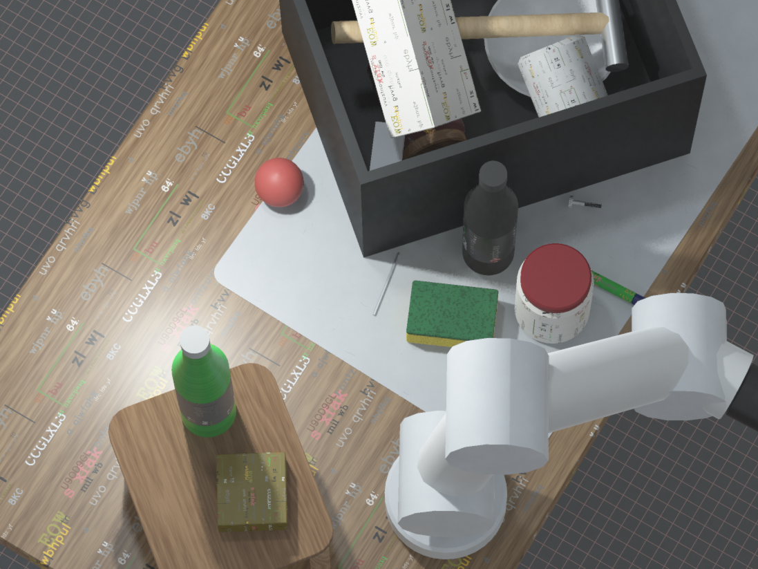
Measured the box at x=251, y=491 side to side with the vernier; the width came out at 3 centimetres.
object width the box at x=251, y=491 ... 3 centimetres.
